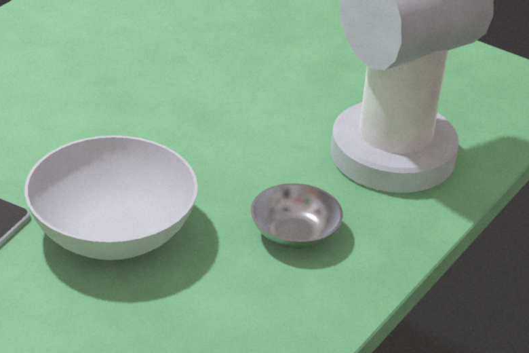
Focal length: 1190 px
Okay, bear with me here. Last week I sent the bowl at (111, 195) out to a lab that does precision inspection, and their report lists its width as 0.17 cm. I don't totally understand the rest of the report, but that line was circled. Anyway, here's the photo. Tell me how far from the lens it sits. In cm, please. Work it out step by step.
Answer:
0.17 cm can't be right, so I'll go by the picture.
True span ≈ 17.4 cm
Edge pixels: (26, 197), (195, 197)
Apparent span = 195 - 26 = 169 px
Distance from the camera = focal length * true span / apparent span = 1190 * 17.4 / 169 = 122.5 cm
